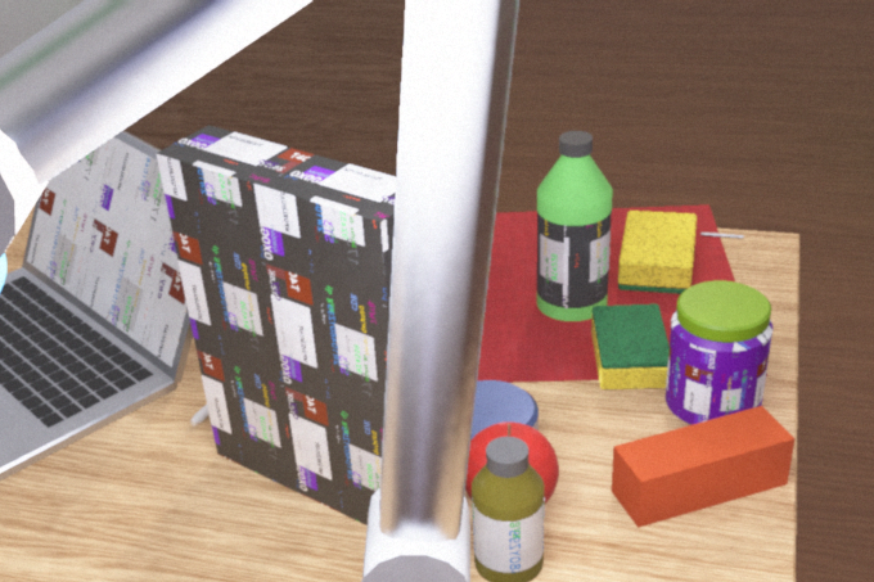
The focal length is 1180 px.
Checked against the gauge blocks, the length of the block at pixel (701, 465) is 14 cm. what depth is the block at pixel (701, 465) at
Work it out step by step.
Real size = 14.0 cm (your figure)
Edges: (611, 491), (793, 441)
Size in pixels = √((793 − 611)² + (491 − 441)²) = 189 px
Distance from the camera = focal length × real size ÷ size in pixels = 1180 × 14.0 ÷ 189 = 87.4 cm
